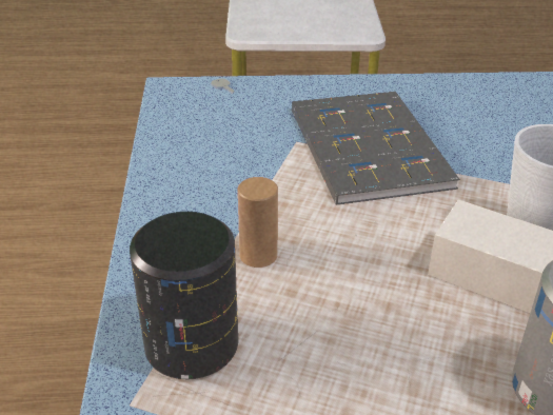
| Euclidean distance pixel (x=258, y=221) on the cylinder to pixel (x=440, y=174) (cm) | 23.3 |
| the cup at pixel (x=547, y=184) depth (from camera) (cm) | 60.3 |
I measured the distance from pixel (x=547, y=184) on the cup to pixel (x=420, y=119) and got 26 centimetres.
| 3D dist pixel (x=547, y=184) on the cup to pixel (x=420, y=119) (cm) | 26 |
